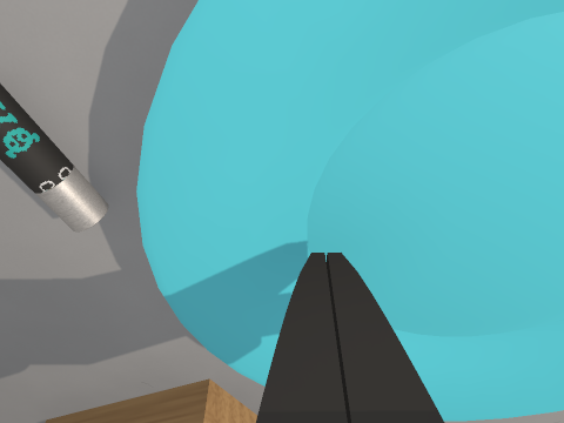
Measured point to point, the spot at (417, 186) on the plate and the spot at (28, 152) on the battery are 11.9 cm apart.
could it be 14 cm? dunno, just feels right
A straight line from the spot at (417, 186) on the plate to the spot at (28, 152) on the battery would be 11.9 cm long.
